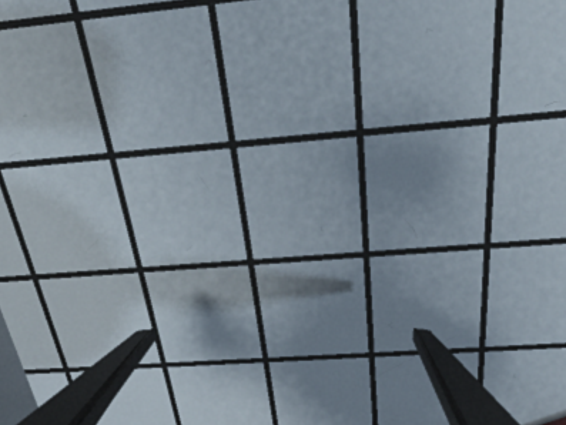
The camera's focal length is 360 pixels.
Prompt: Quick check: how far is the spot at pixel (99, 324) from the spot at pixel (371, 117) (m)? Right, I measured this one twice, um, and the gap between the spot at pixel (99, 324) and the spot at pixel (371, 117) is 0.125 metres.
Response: 0.125 metres.

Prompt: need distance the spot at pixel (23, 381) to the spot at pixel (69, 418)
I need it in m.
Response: 1.304 metres.

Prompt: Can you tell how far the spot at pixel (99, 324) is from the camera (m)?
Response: 0.141 metres.

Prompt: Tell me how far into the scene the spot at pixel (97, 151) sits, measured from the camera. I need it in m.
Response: 0.124 metres.

